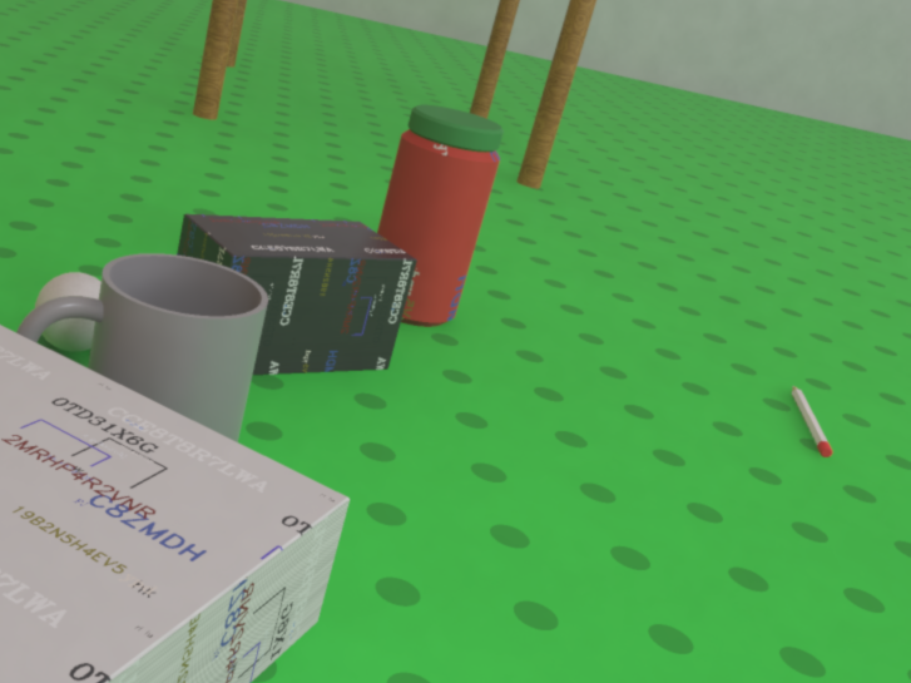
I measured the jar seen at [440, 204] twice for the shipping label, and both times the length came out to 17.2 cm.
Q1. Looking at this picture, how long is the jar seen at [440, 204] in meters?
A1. 0.172 meters

